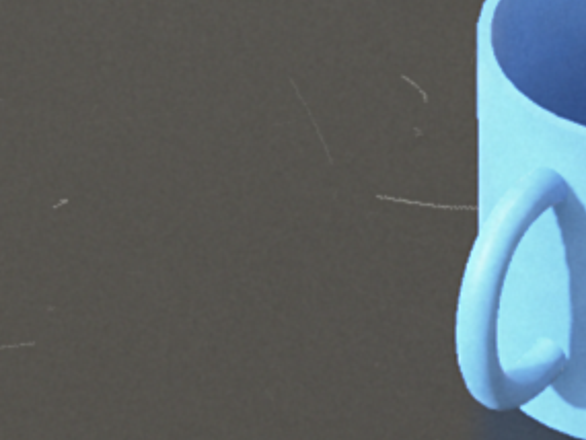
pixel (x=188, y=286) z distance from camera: 4.9ft
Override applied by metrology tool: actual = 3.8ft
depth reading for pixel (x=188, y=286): 3.8ft
